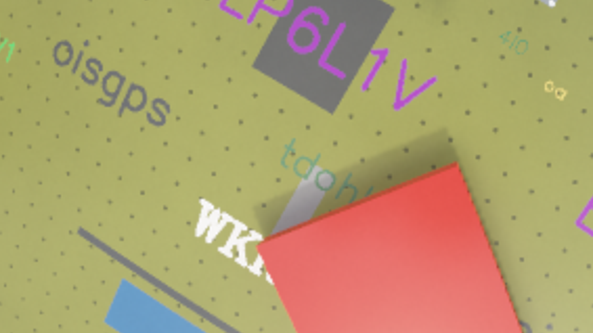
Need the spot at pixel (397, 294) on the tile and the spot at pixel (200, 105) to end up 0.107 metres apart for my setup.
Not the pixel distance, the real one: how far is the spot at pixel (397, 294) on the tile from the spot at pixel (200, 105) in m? around 0.078 metres
